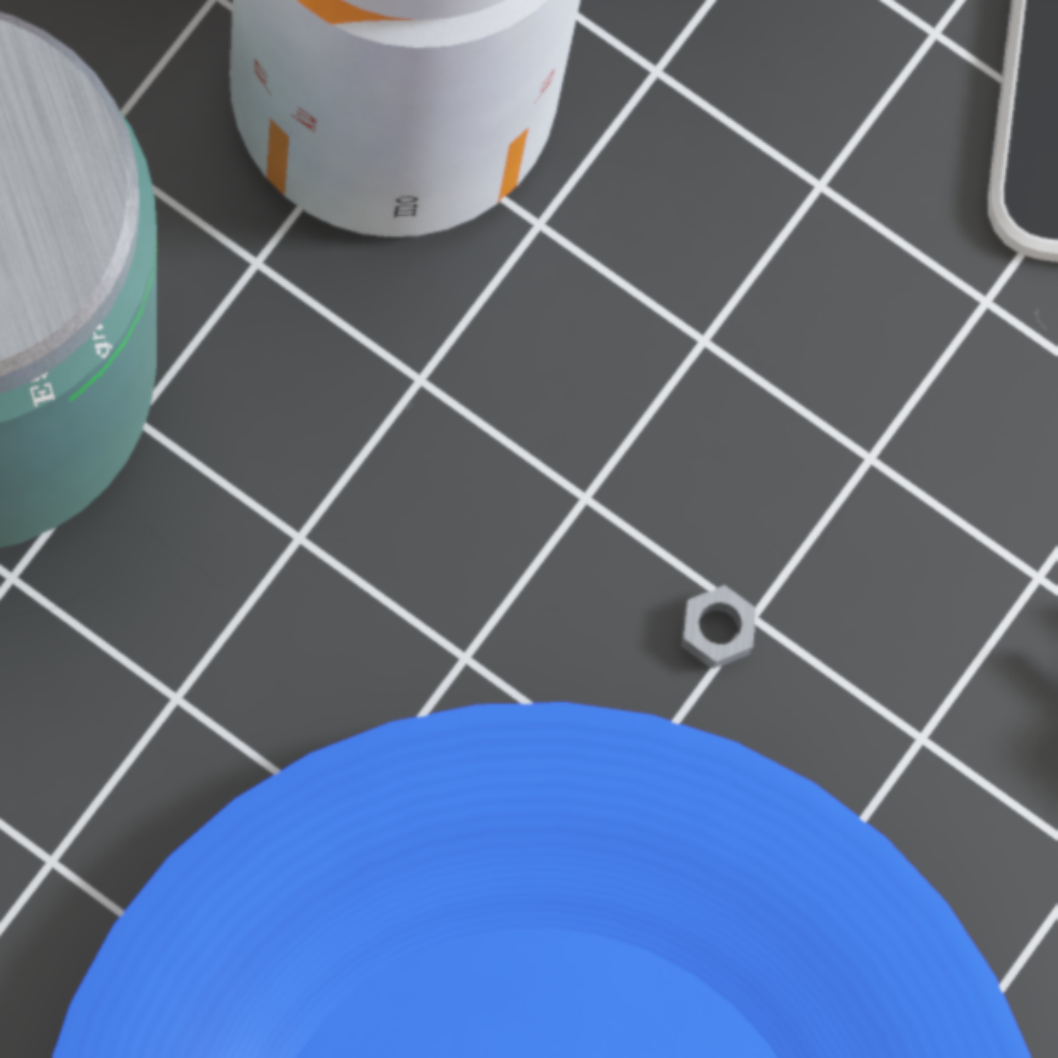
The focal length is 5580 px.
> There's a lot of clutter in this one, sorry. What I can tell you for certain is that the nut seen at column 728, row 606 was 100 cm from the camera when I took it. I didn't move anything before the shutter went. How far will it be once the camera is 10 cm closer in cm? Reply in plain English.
It works out to 90 cm.
